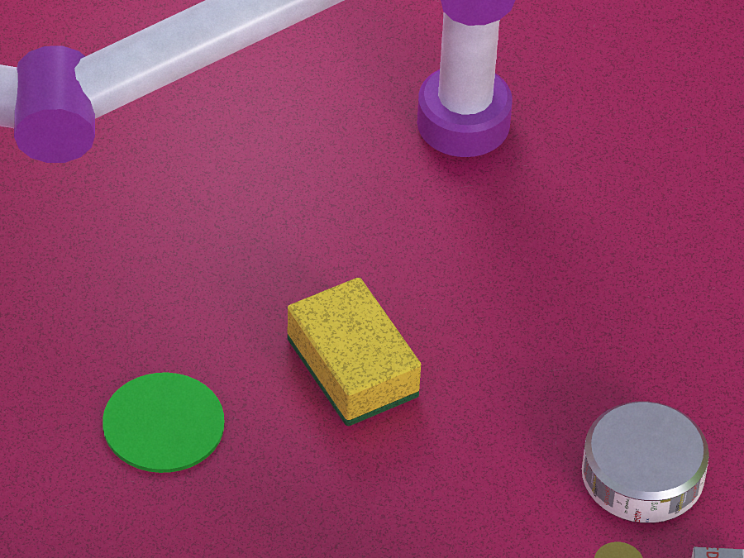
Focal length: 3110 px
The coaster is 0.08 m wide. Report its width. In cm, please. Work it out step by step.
Actual size ≈ 8.0 cm (from the question)
There's nothing to calculate: the width is 8.0 cm.
